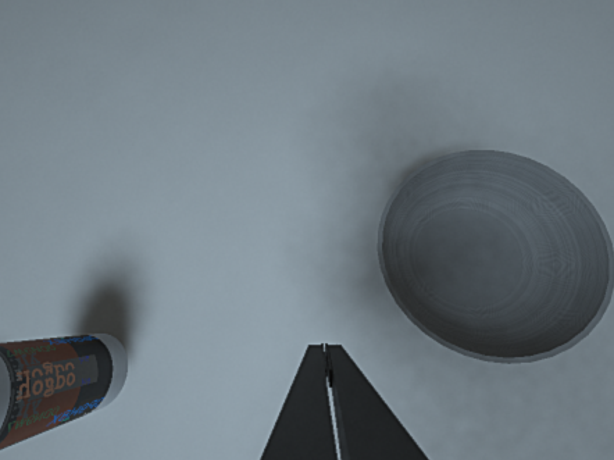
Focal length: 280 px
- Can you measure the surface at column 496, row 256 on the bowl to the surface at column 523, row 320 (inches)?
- roughly 1.7 inches
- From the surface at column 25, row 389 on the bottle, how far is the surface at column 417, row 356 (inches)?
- roughly 9 inches
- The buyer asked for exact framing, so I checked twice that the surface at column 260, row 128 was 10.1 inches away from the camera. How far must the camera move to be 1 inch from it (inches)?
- 9.1 inches
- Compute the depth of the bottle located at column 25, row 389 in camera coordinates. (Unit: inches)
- roughly 5.6 inches
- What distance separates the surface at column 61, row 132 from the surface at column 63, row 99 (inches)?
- roughly 1.6 inches
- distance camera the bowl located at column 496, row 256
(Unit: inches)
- roughly 7.8 inches
